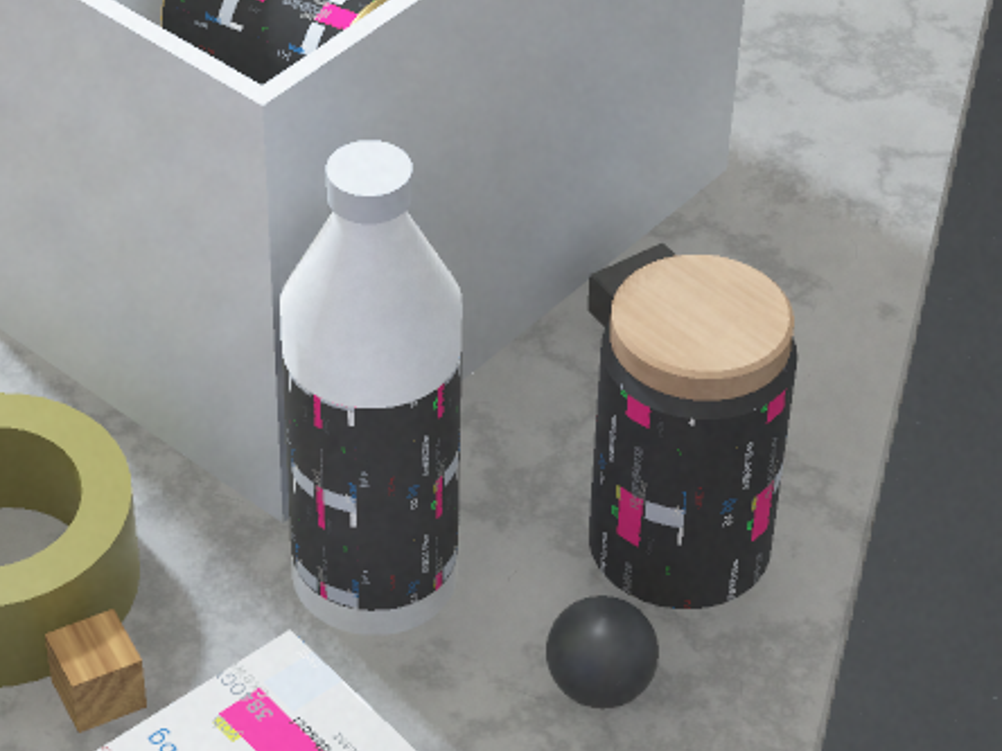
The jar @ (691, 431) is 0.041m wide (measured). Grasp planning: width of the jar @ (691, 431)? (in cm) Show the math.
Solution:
Actual span ≈ 4.1 cm (from the question)
So the width is 4.1 cm.
